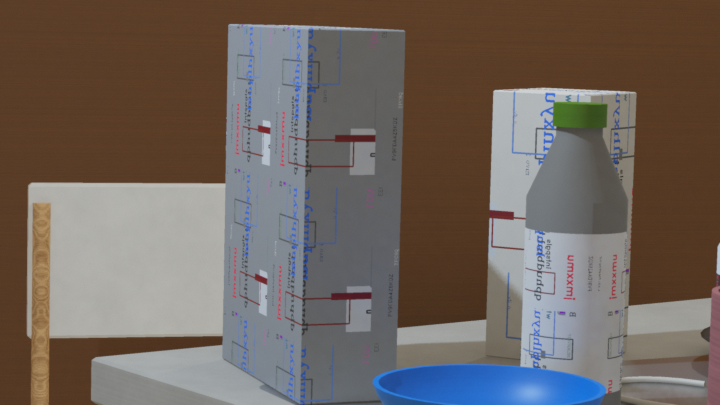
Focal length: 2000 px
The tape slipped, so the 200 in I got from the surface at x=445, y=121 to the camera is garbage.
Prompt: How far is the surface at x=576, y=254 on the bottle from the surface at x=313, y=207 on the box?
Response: 5.9 in

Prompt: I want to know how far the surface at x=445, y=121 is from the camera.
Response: 156.7 in

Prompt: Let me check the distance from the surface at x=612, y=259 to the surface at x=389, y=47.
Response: 6.8 in

